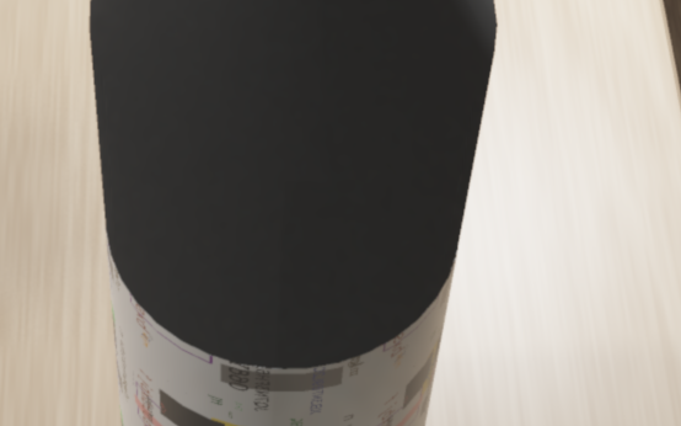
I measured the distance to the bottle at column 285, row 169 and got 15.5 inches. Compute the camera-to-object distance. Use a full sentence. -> The range from the camera to the bottle at column 285, row 169 is 15.5 inches.
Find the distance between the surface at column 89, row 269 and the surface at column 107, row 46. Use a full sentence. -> The Euclidean distance from the surface at column 89, row 269 to the surface at column 107, row 46 measures 10.1 inches.
